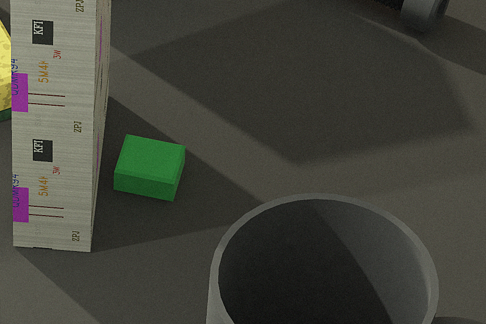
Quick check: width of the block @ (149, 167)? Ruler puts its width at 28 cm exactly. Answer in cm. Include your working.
28 cm can't be right, so I'll go by the picture.
Distance from the camera ≈ 111.3 cm
Edges: (118, 161), (180, 174)
Size in pixels = √((180 − 118)² + (174 − 161)²) = 63 px
Focal length ≈ 2580 px
Physical size = distance from the camera × size in pixels ÷ focal length = 111.3 × 63 ÷ 2580 = 2.7 cm
